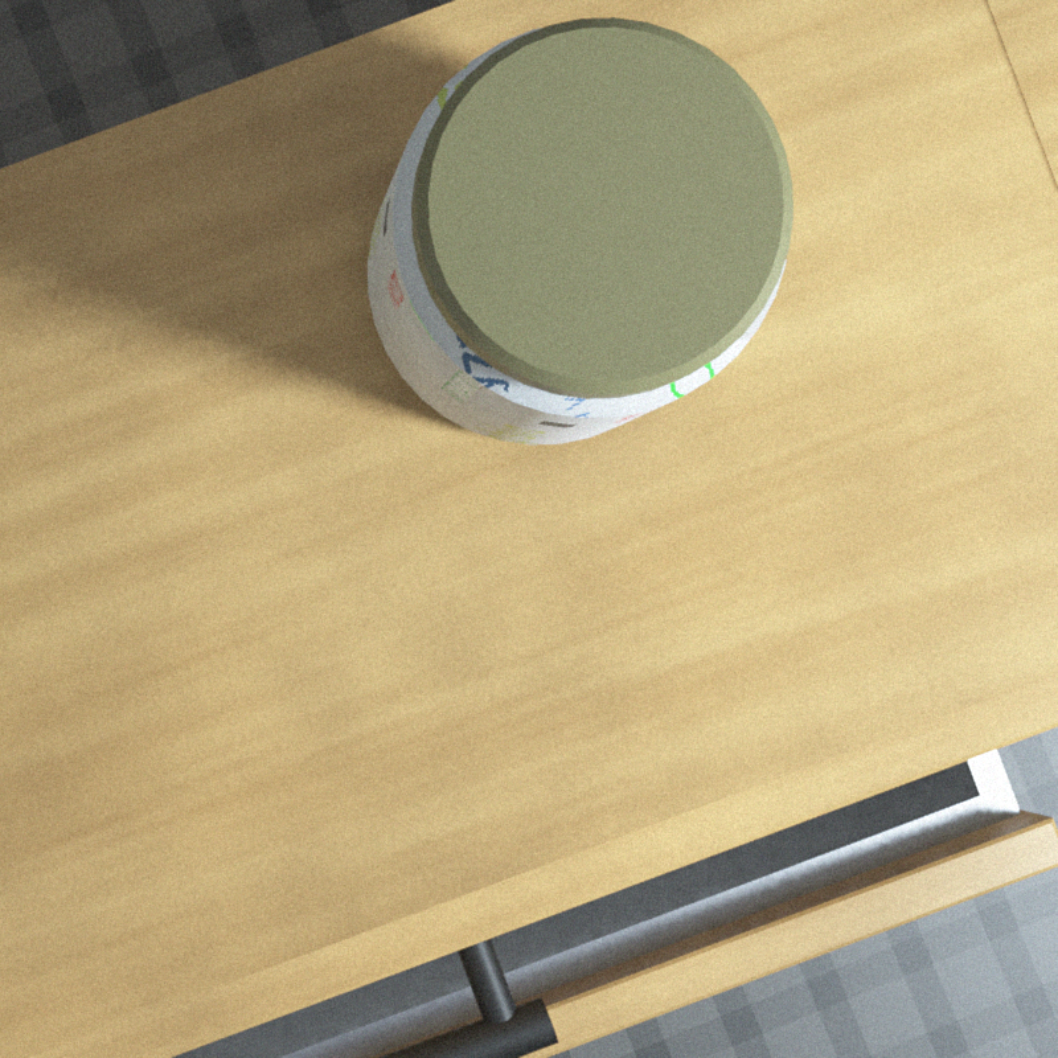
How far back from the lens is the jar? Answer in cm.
Depth: 52.2 cm.
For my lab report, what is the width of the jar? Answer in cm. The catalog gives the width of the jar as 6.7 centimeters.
I'll go with the given 6.7 cm.
